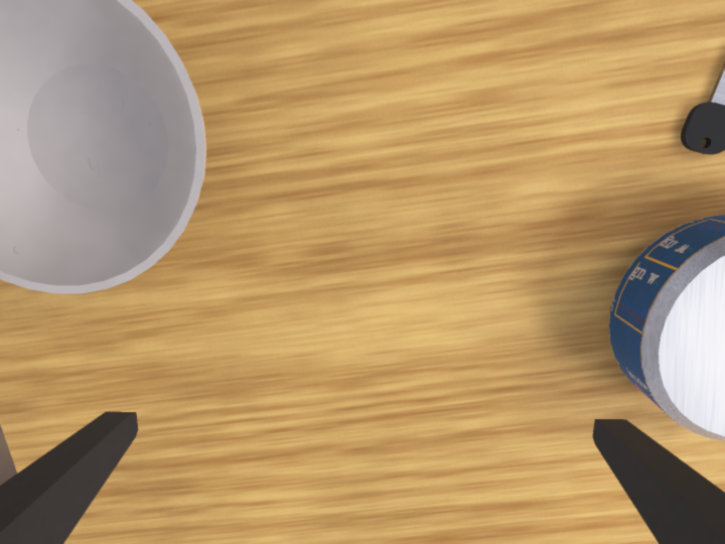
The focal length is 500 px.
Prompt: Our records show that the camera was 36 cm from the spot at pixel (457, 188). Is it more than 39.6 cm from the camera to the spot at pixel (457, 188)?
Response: nope

